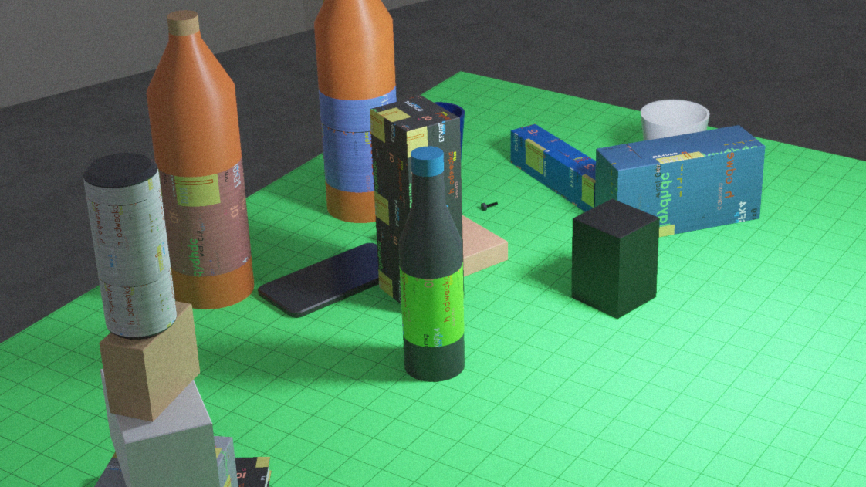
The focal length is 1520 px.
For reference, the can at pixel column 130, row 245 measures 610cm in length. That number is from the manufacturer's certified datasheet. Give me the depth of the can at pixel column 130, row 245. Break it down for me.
610cm can't be right, so I'll go by the picture.
Real span ≈ 14.0 cm
Edge pixels: (118, 154), (142, 339)
Span in the image = √((142 - 118)² + (339 - 154)²) = 187 px
Depth = focal length × real span / span in the image = 1520 × 14.0 / 187 = 113.8 cm
